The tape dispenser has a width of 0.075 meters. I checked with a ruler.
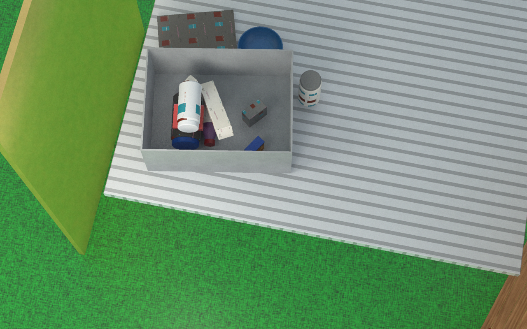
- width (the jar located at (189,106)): 0.06 meters
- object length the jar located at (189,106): 0.14 meters
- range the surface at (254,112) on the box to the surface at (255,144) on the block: 0.09 meters
